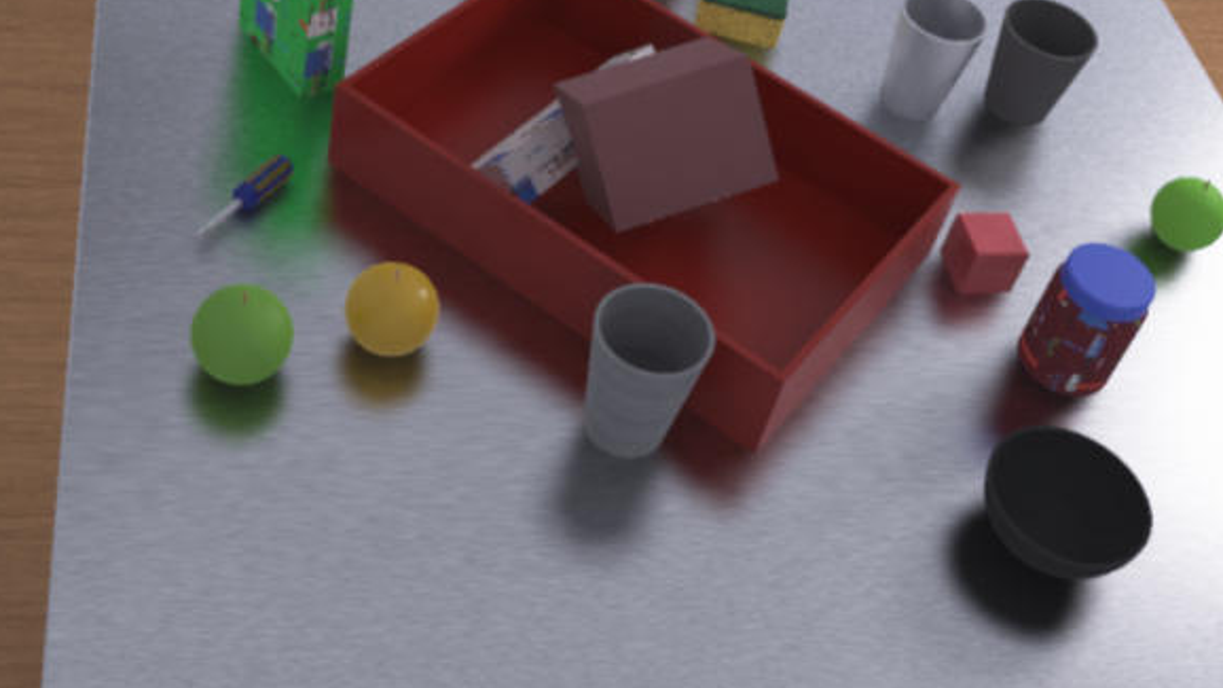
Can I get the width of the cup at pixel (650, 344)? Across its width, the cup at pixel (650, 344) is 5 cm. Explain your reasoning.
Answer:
Physical span = 5.0 cm (your figure)
No estimate is needed, so the answer is 5.0 cm.
